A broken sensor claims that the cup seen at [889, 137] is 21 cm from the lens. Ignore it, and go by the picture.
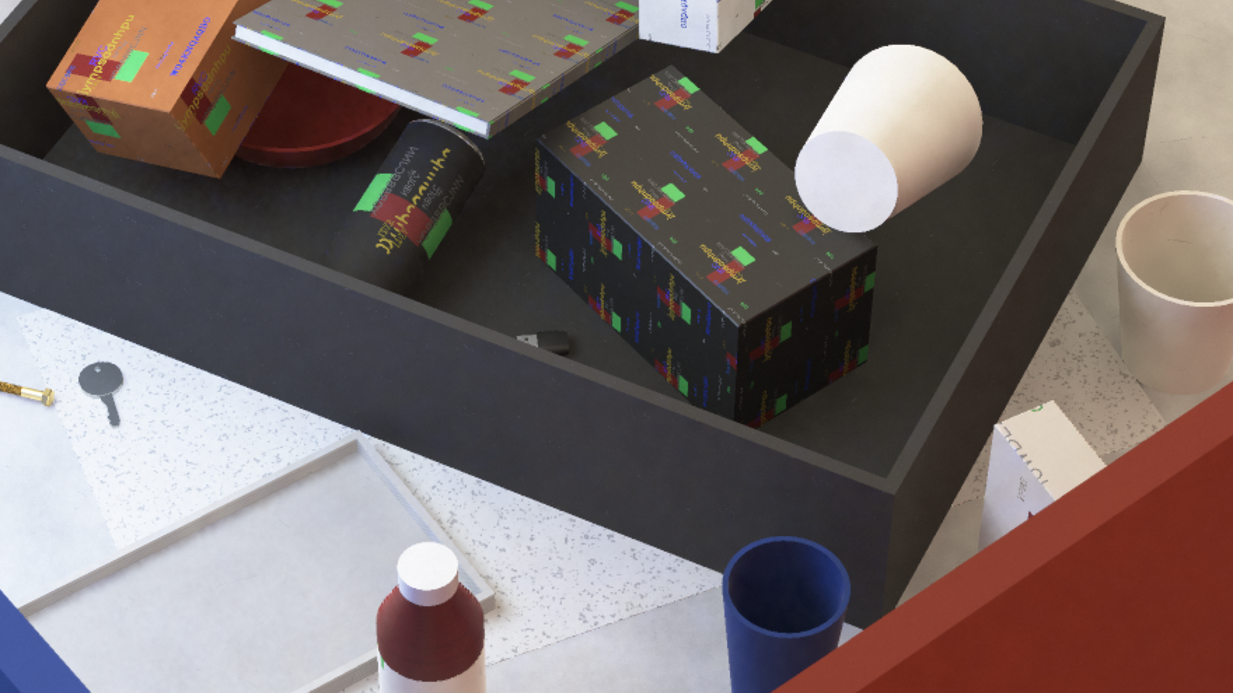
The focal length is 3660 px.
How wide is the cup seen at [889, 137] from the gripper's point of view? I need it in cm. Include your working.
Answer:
Distance from the camera: about 203.8 cm
Edges: (845, 80), (921, 196)
Span in the image = sqrt((921 - 845)^2 + (196 - 80)^2) = 139 px
Real span = distance from the camera * span in the image / focal length = 203.8 * 139 / 3660 = 7.7 cm
